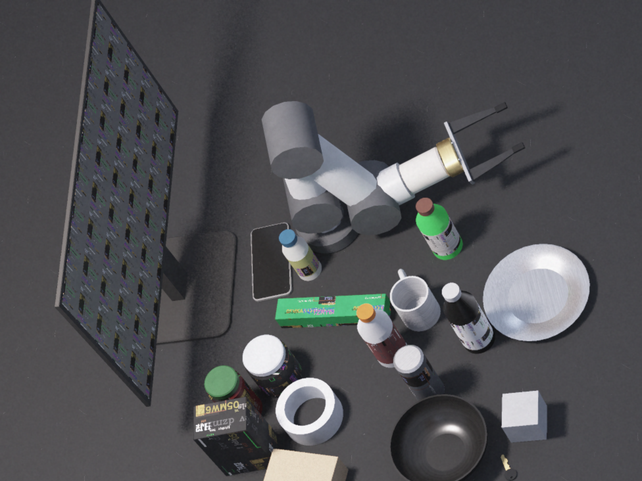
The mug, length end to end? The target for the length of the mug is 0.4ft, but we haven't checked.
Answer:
0.3ft
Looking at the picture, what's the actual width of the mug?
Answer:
0.2ft
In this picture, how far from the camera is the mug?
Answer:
13ft
